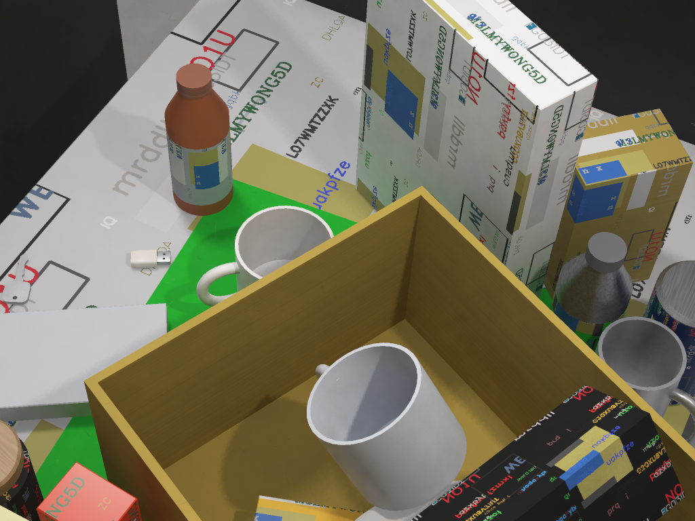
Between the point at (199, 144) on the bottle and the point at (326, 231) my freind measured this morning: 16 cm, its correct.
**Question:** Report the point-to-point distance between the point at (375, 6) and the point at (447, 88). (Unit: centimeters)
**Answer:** approximately 11.4 centimetres

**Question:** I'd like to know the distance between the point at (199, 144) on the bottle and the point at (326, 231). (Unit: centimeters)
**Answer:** 16 centimetres

